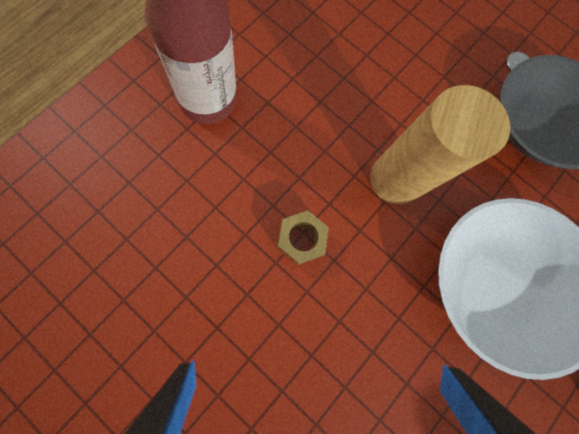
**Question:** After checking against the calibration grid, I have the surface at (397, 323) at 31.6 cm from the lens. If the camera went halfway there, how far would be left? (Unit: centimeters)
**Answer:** That would be 15.8 cm.

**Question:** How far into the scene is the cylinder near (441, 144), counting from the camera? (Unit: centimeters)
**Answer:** That's 22.7 cm.

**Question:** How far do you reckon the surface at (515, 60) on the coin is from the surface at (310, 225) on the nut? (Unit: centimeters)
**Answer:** Straight line: 30.7 cm.

